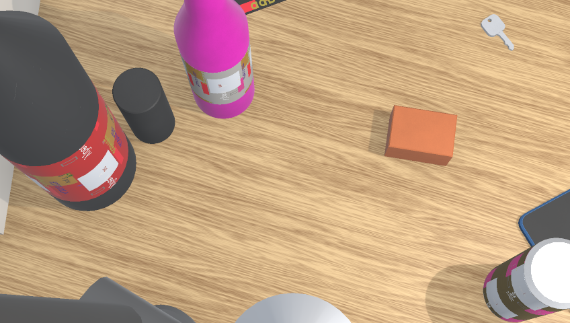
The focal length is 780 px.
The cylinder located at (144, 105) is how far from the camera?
Its depth is about 664 millimeters.
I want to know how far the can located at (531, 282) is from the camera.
578 millimeters or so.
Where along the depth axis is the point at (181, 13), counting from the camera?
It's about 604 millimeters away.
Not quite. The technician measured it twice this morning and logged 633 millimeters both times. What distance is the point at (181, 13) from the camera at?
From what you told me, 633 millimeters.
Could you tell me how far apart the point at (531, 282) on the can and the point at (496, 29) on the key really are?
It comes to 311 millimeters.
